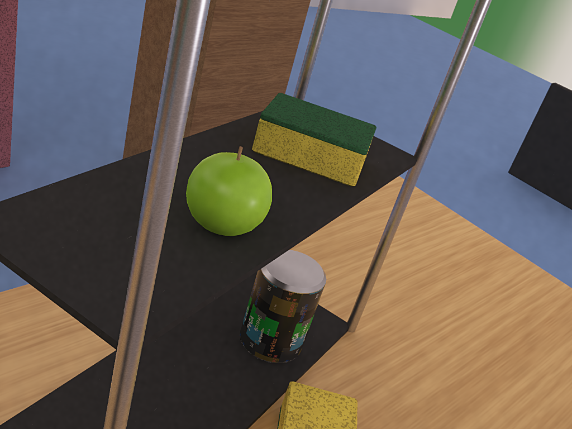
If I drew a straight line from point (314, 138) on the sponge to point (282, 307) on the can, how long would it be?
19.4 cm
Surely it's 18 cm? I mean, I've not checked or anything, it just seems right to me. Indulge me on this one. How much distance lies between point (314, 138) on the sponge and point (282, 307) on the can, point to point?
19.4 cm
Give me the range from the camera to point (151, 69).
183.8 cm
